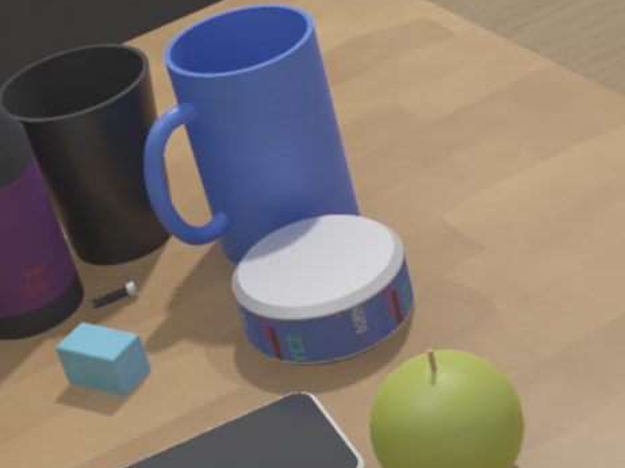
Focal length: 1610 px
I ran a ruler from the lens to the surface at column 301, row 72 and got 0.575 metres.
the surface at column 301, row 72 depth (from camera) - 0.575 metres.
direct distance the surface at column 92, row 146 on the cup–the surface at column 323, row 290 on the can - 0.115 metres.
